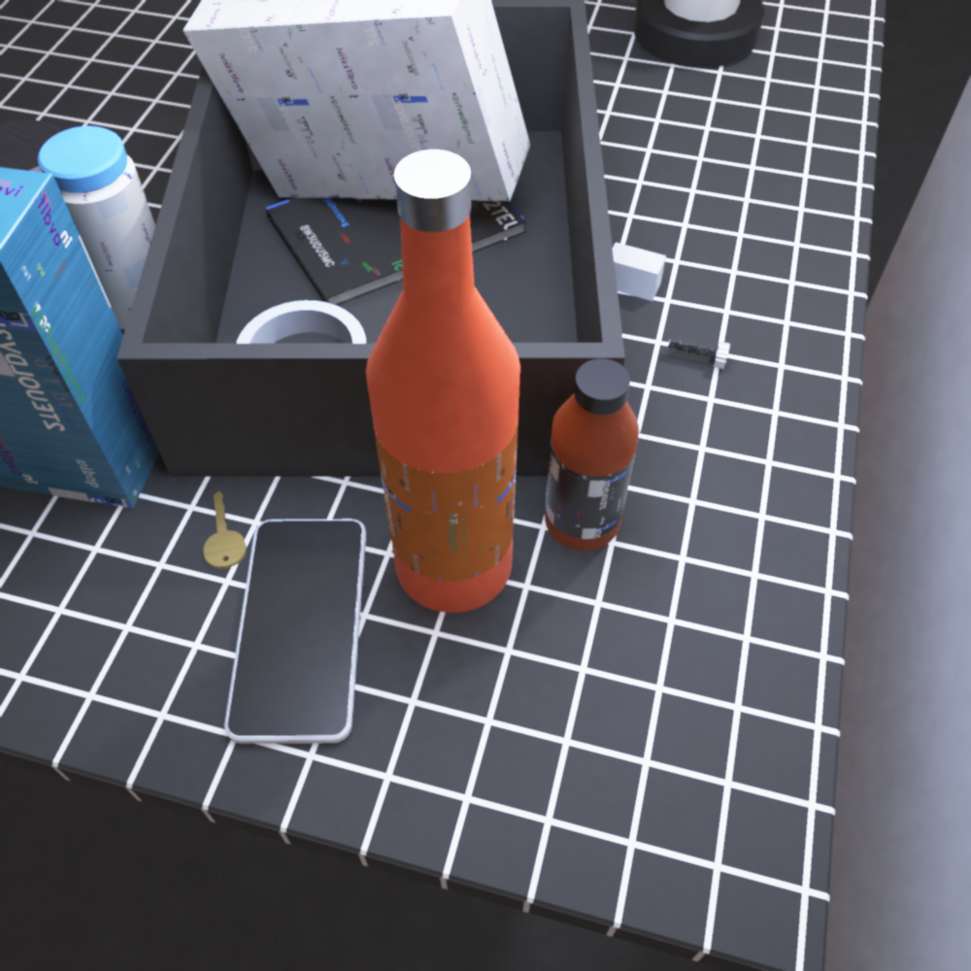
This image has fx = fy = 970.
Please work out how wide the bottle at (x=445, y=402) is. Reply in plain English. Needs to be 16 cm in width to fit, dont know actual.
The bottle at (x=445, y=402) has a width of 7.3 cm.
